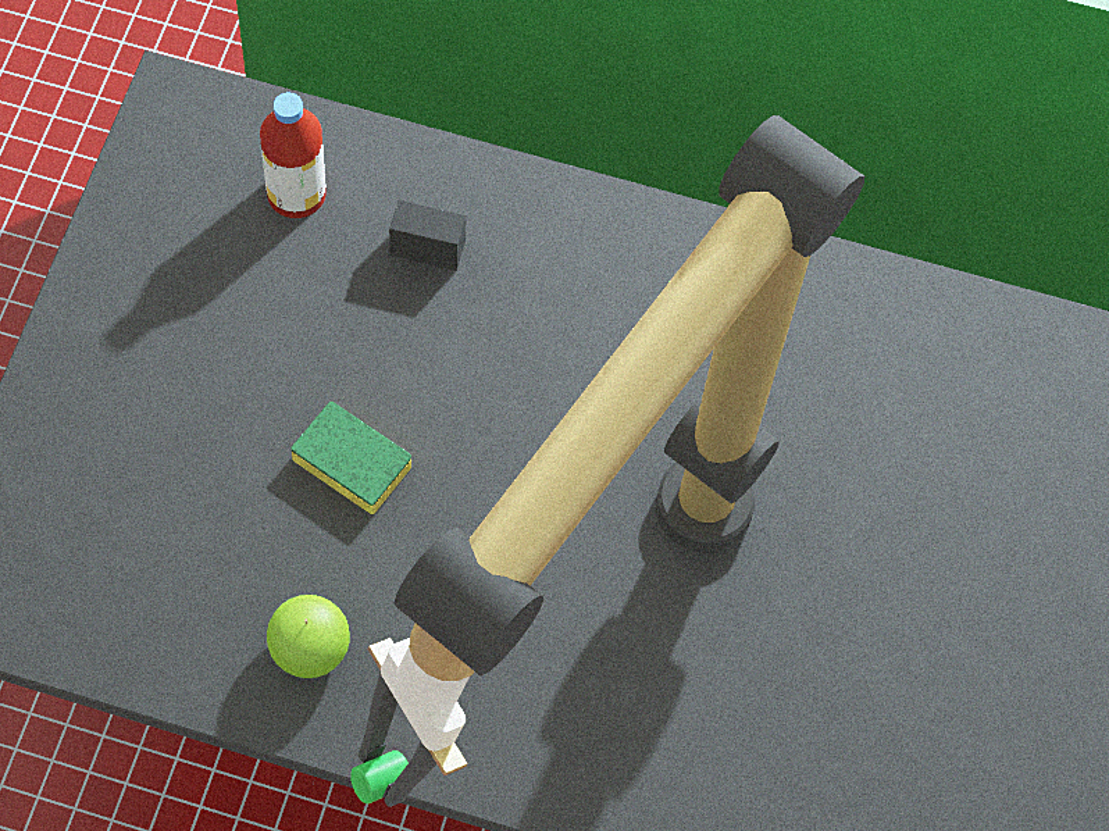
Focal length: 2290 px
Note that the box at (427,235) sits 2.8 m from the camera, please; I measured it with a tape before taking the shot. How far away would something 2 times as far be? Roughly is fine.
5.6 m
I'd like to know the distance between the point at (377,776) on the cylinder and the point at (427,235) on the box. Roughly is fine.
0.8 m
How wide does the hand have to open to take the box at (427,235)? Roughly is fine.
0.1 m
